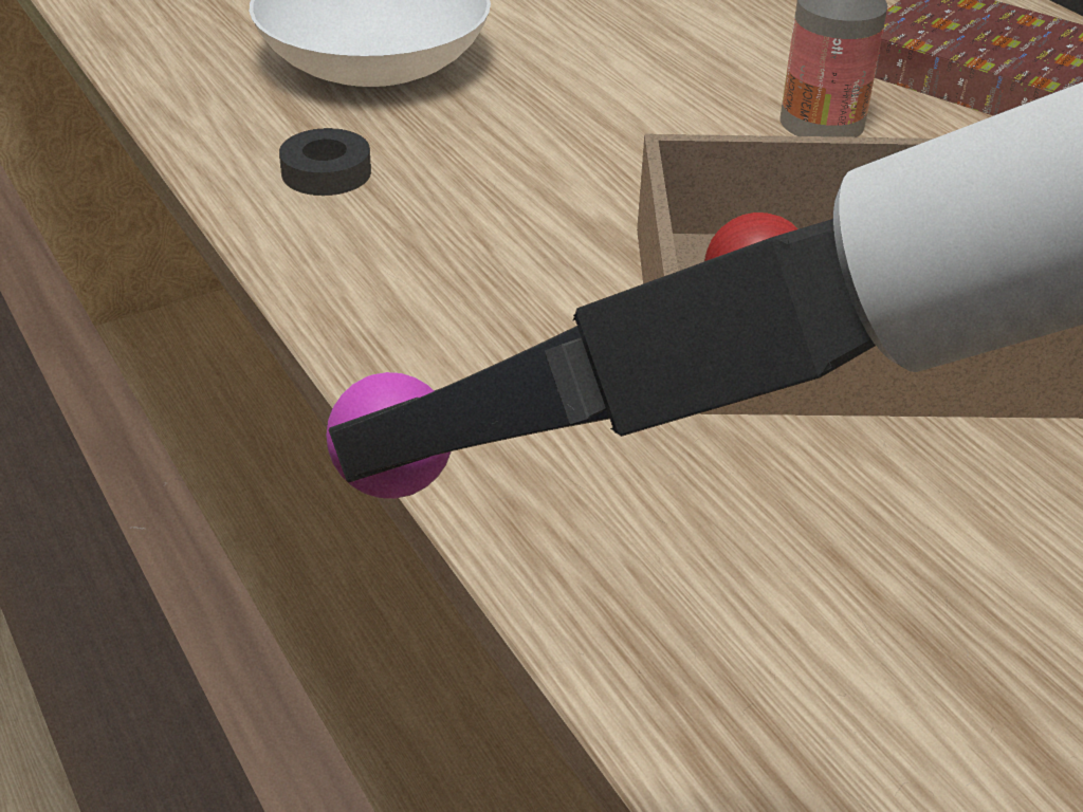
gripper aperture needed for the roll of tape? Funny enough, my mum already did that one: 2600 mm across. 2600 mm can't be right. It looks like about 64 mm.
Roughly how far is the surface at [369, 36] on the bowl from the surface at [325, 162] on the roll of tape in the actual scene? roughly 243 mm
